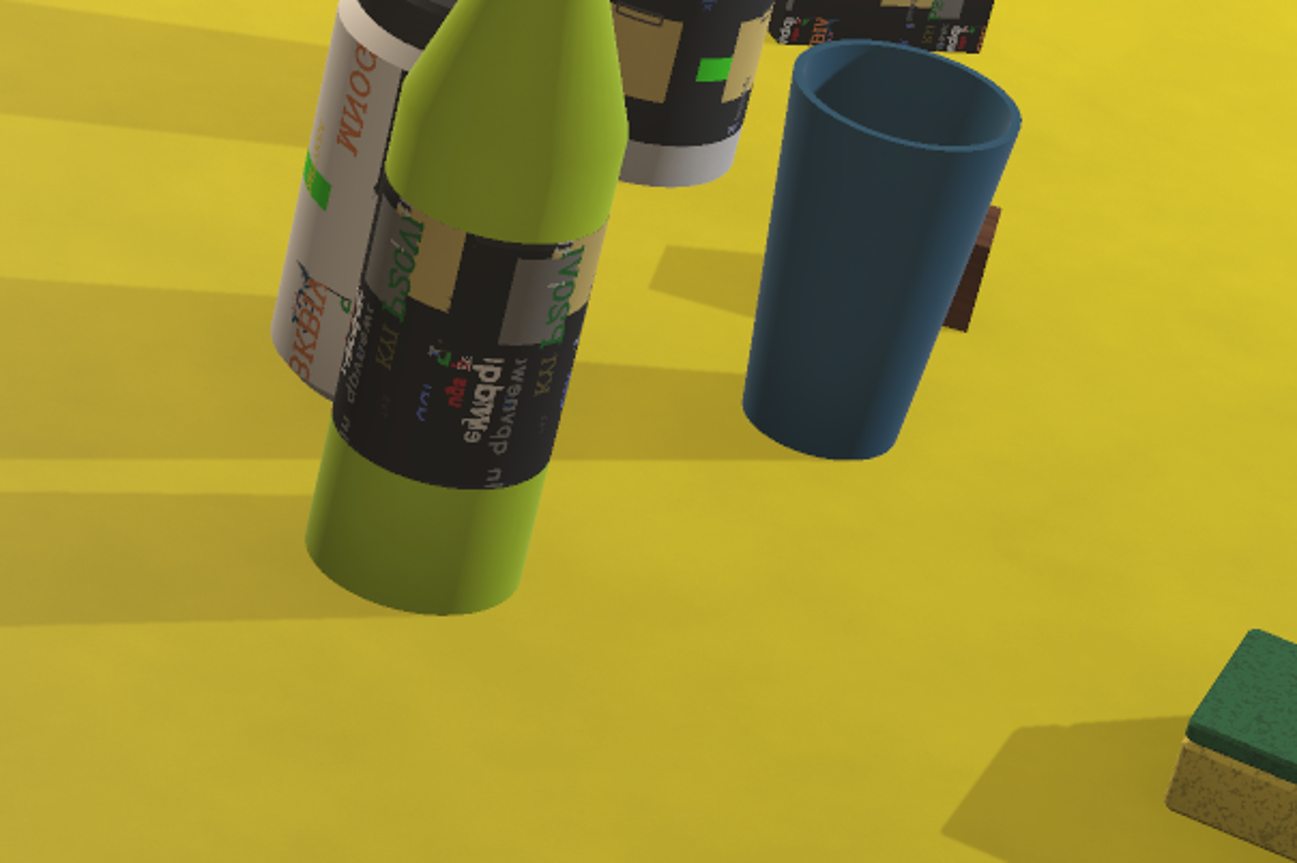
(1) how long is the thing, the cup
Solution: ~0.12 m.
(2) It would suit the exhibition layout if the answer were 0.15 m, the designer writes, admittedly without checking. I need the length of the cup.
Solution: ~0.12 m.
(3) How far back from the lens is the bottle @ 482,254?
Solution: ~1.24 m.
